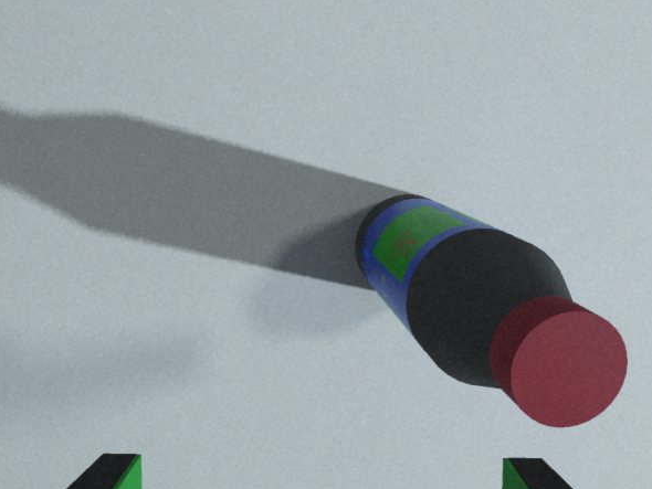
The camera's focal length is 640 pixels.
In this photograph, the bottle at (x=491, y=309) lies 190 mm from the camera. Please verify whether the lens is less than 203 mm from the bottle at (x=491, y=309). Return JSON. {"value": true}
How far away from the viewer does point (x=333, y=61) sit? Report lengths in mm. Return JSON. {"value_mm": 304}
